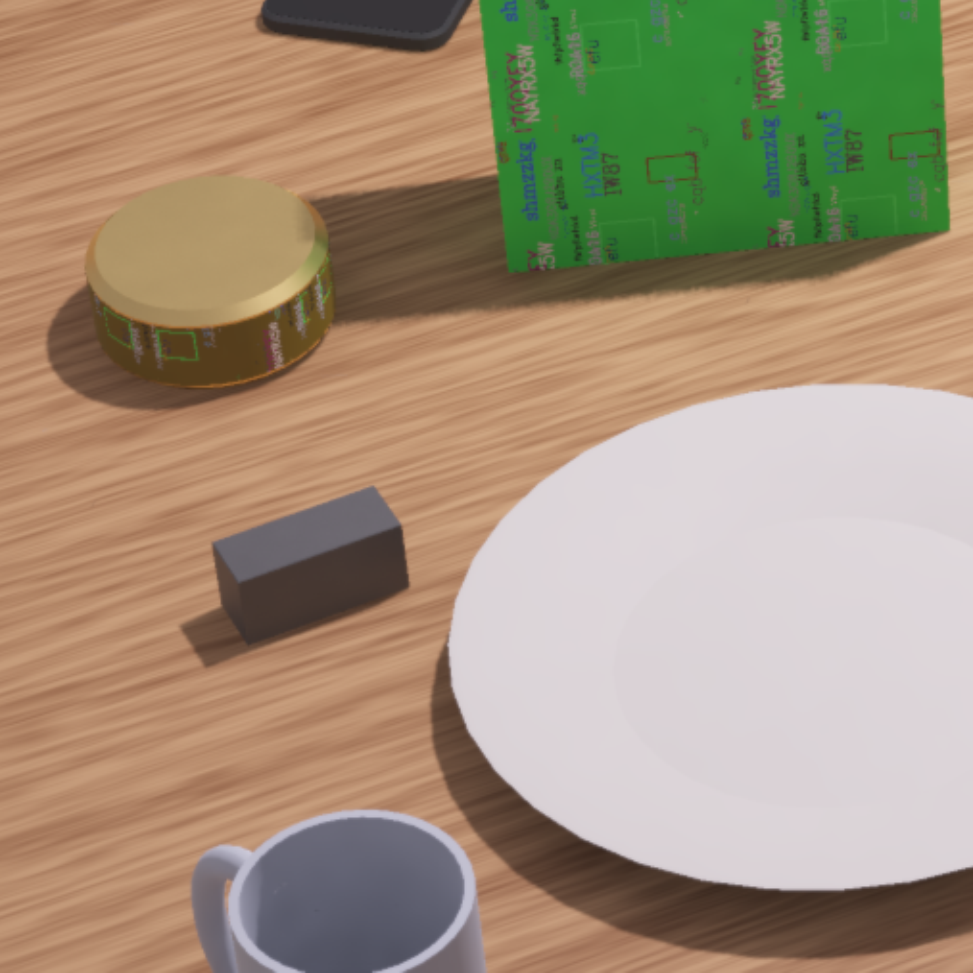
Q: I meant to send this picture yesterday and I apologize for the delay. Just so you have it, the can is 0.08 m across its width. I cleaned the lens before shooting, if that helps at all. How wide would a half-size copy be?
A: That comes to 0.04 m.
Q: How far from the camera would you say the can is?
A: 1.74 m.
